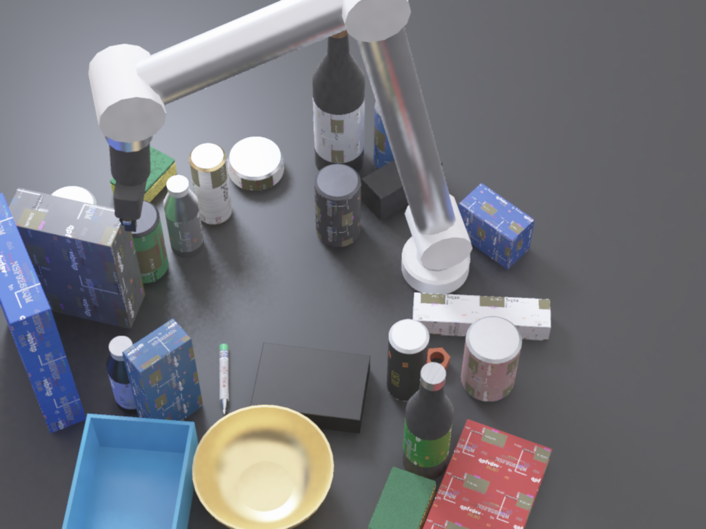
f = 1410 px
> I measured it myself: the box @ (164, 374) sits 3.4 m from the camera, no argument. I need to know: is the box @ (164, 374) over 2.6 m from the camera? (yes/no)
yes
